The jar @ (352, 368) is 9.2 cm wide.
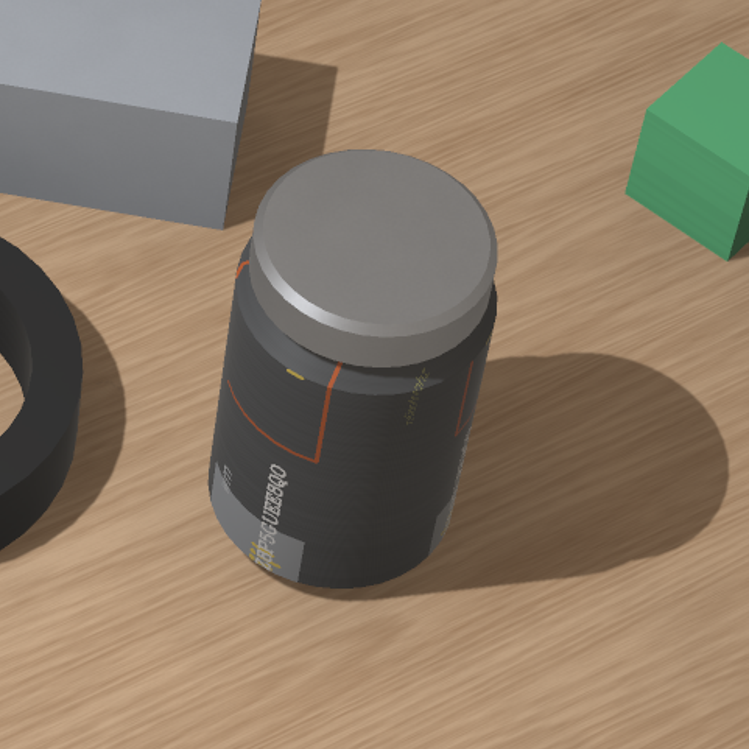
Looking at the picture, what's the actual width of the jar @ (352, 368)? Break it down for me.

True span = 9.2 cm (from the question)
There's nothing to calculate: the width is 9.2 cm.
